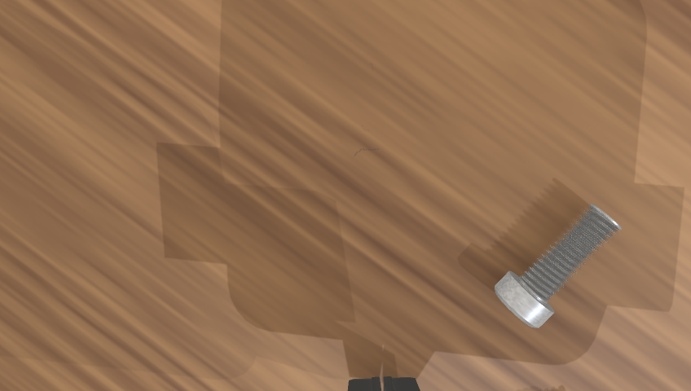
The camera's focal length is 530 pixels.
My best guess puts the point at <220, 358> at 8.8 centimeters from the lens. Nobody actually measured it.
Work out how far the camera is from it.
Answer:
13.4 centimeters.
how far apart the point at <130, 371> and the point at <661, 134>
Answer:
13.7 centimeters.
